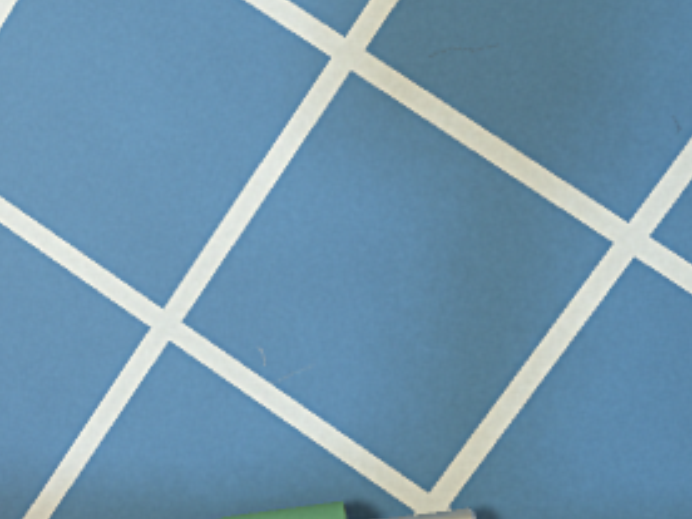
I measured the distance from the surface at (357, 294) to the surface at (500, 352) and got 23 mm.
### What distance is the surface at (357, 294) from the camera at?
147 mm.

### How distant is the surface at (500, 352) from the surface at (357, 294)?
23 mm.

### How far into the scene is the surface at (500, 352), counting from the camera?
148 mm.

